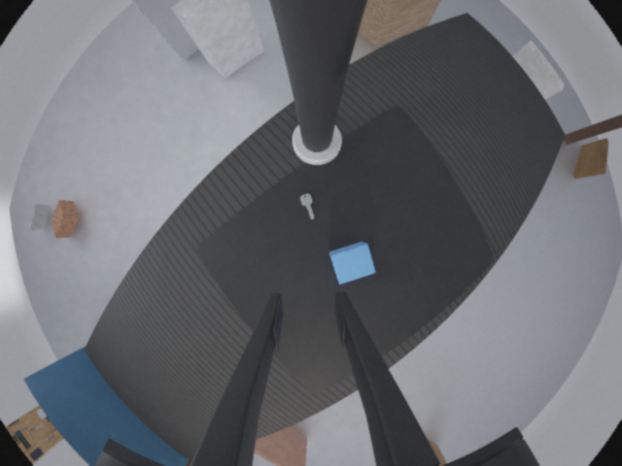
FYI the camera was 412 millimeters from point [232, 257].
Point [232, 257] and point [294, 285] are 130 millimeters apart.
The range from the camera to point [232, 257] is 412 millimeters.
